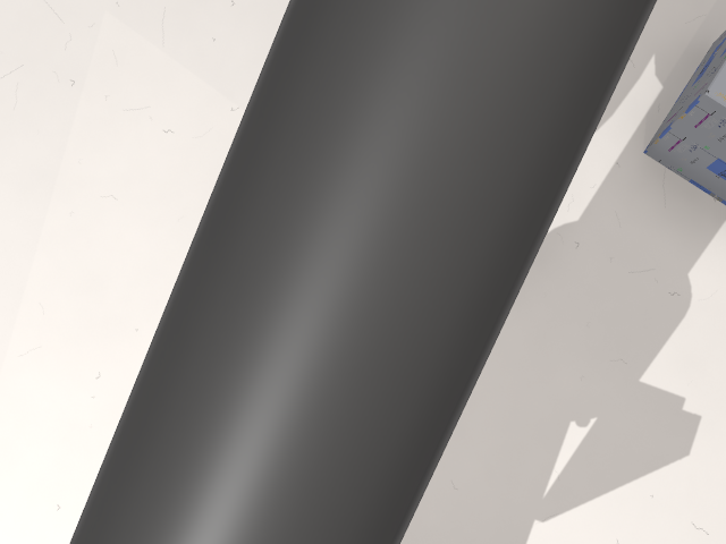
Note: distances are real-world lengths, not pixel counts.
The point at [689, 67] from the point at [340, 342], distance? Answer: 576mm
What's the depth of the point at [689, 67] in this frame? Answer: 792mm
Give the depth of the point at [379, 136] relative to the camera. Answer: 249mm
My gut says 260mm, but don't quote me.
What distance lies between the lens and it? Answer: 249mm
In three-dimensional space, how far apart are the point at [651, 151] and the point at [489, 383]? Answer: 149mm
